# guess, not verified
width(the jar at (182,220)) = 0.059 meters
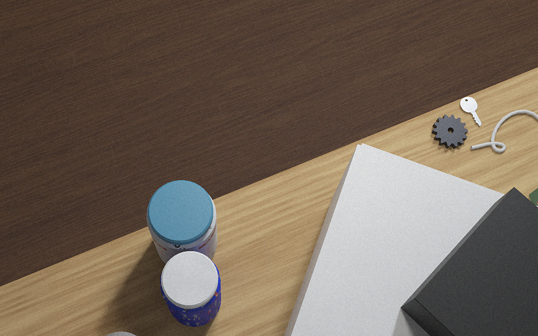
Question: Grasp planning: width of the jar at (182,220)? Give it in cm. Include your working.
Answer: Distance ≈ 78.7 cm
Edge pixels: (147, 224), (216, 217)
Size in pixels = √((216 - 147)² + (224 - 217)²) = 69 px
Focal length ≈ 680 px
True size = distance · size in pixels / focal length = 78.7 · 69 / 680 = 8.0 cm
